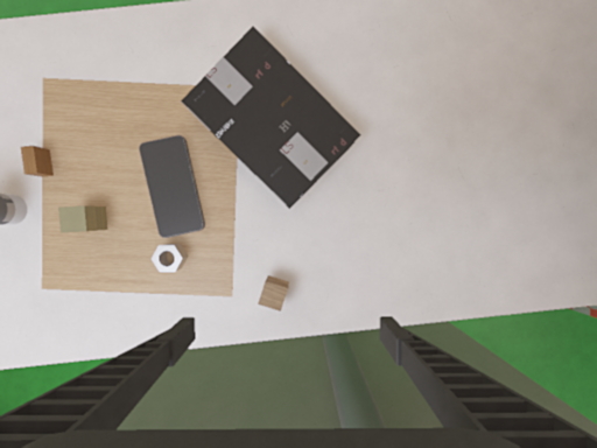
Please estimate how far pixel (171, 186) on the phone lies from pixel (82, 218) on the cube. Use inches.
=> I'd say 4.8 inches.
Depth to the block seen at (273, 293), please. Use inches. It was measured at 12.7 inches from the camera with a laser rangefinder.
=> Using the given value, 12.7 inches.
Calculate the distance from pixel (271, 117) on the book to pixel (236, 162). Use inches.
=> I get 3.4 inches.
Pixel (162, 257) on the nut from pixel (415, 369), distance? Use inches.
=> I get 14.1 inches.
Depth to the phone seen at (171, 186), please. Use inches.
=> The depth is 13.5 inches.
